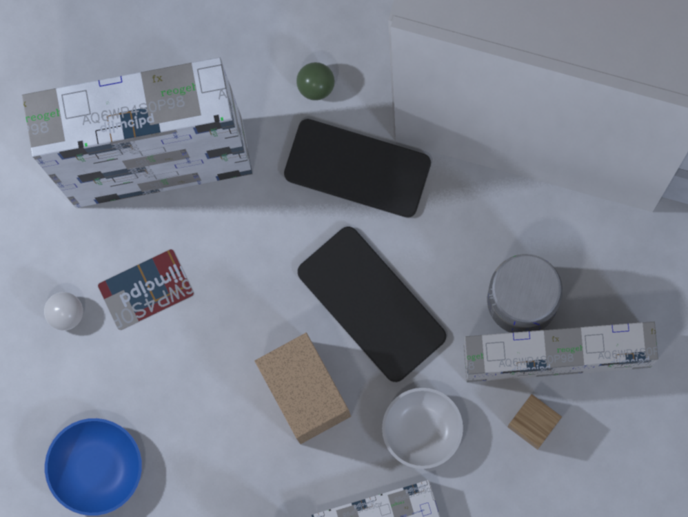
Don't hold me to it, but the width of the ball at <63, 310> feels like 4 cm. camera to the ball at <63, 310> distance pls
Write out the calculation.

Actual size ≈ 3.8 cm
Edge pixels: (44, 311), (82, 311)
Apparent size = 82 - 44 = 38 px
Focal length ≈ 2440 px
Depth = focal length · actual size / apparent size = 2440 · 3.8 / 38 = 244.0 cm
